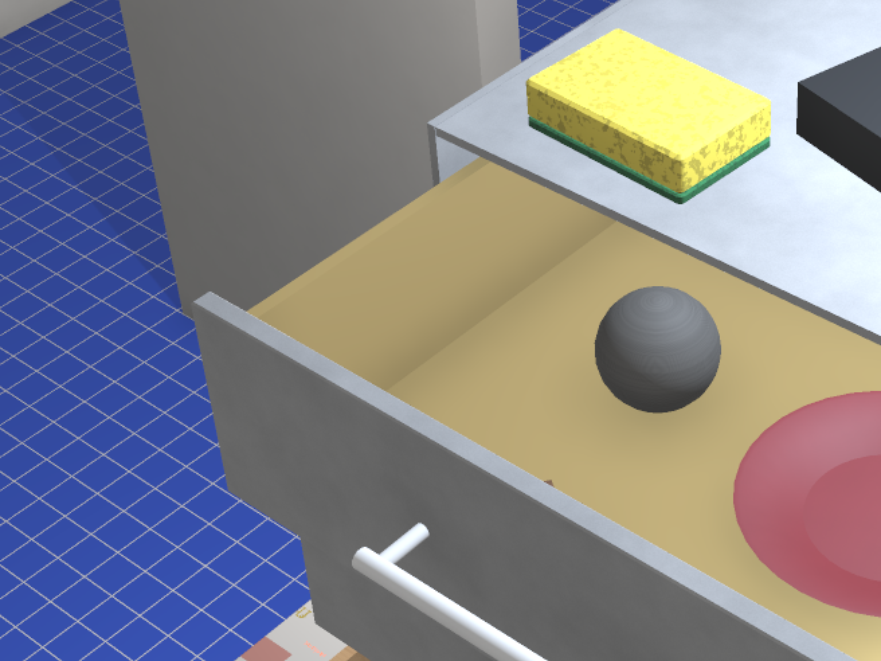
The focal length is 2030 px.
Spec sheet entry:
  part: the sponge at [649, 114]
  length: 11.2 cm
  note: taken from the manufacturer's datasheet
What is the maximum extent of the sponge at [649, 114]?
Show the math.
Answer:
Physical span ≈ 11.2 cm, as given
So the length is 11.2 cm.
